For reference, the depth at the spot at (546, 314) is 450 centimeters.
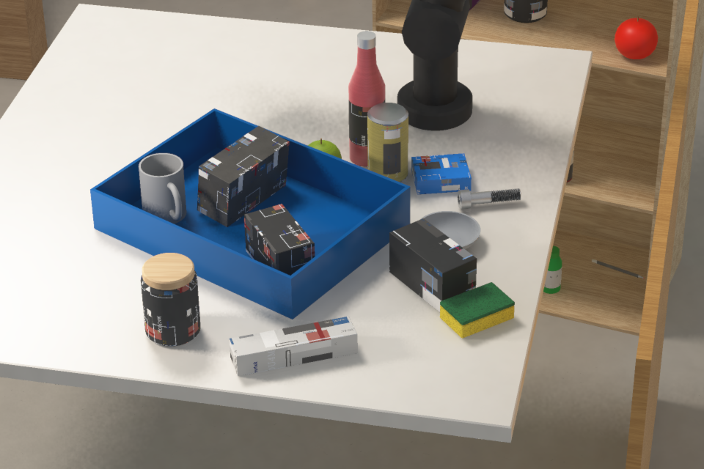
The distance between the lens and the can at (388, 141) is 333 centimeters.
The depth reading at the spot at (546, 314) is 450 centimeters.
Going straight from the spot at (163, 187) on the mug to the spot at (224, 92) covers 46 centimeters.
